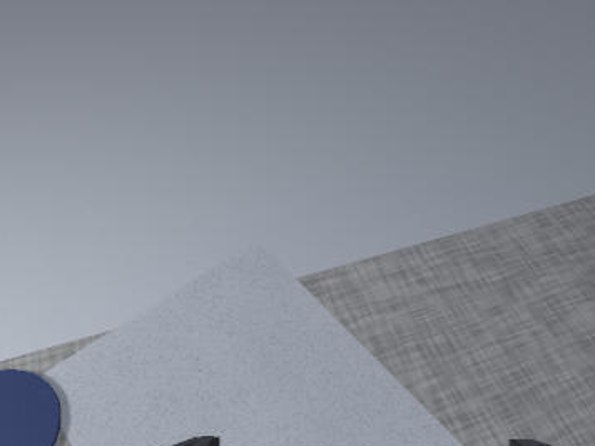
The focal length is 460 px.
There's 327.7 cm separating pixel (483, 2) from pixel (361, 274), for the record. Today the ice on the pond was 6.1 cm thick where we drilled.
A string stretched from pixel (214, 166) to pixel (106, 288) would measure 73.7 cm.
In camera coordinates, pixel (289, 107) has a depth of 240.5 cm.
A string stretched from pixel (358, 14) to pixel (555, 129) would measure 144.4 cm.
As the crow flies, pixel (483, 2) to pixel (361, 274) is 327.7 cm.
